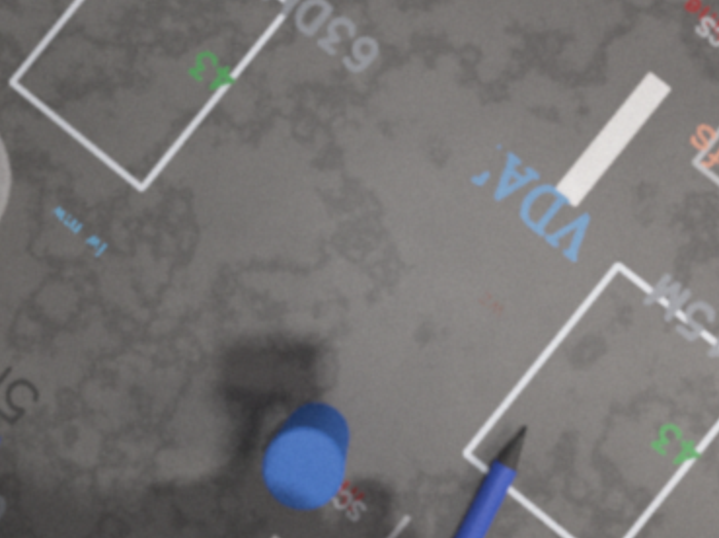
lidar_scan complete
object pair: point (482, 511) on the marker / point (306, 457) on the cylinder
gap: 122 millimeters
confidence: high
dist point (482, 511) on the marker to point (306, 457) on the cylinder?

122 millimeters.

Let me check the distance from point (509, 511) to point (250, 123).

About 281 millimeters.

